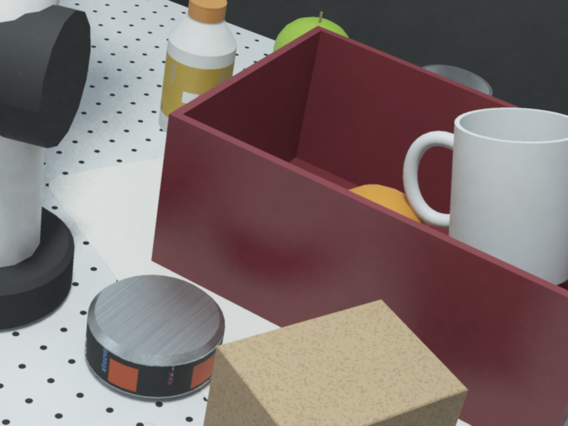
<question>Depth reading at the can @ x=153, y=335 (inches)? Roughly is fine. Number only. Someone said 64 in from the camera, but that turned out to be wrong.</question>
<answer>27</answer>
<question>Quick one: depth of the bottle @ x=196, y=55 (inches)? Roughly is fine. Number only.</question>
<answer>35</answer>
